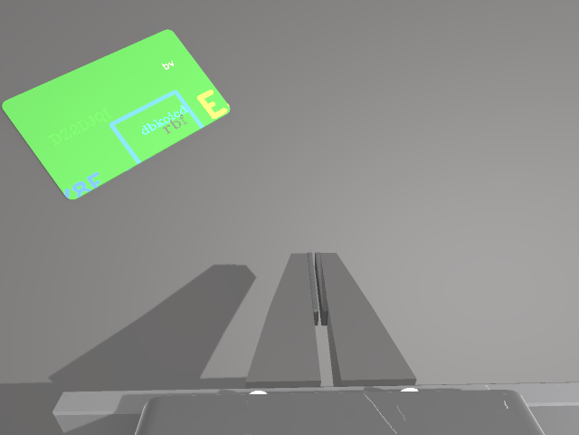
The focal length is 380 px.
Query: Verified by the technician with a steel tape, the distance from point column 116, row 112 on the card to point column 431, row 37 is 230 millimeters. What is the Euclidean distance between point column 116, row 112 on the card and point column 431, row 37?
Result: The answer is 230 millimeters.
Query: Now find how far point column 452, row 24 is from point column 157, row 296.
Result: It comes to 290 millimeters.
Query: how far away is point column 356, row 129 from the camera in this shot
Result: 248 millimeters from the camera.
